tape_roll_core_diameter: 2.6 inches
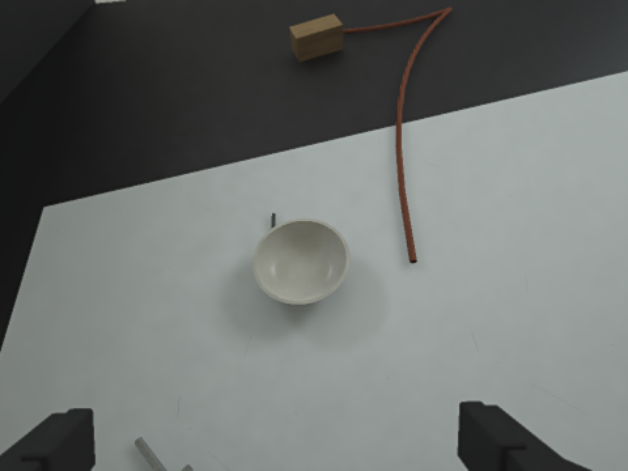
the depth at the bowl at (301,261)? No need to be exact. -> 12 inches
